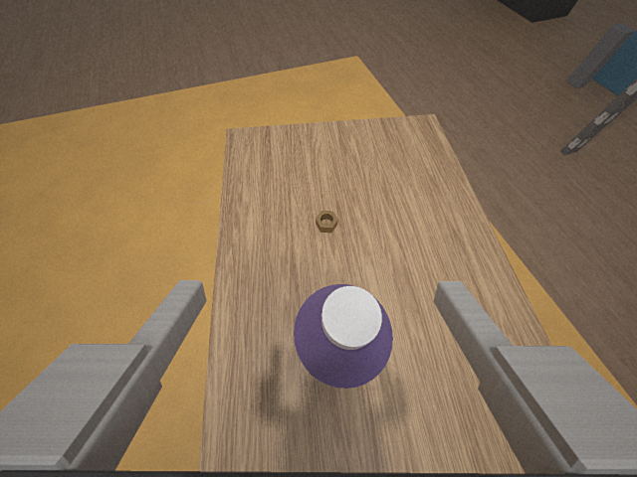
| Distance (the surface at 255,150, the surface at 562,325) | 45.8 cm. |
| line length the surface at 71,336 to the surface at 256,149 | 32.8 cm. |
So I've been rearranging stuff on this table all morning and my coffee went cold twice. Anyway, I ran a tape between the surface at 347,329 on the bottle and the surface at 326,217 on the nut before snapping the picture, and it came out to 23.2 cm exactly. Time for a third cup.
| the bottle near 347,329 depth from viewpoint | 12.8 cm. |
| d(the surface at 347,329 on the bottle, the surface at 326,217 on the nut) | 23.2 cm. |
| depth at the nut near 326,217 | 34.8 cm. |
